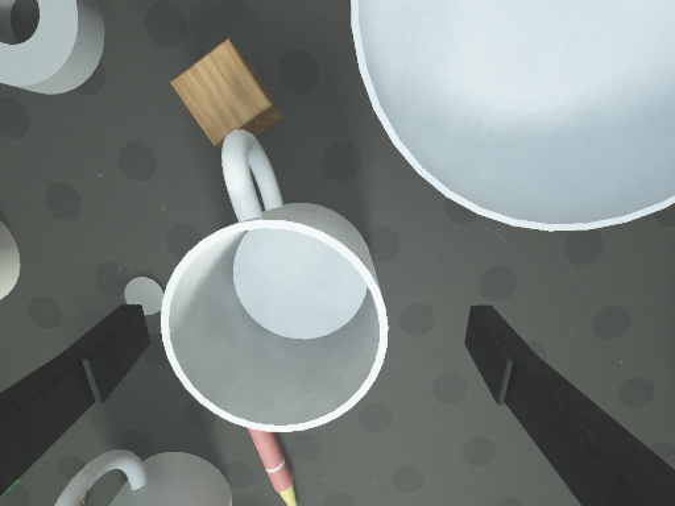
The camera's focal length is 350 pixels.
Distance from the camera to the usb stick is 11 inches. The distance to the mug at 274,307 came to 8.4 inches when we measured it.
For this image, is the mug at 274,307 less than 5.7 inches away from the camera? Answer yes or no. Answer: No.
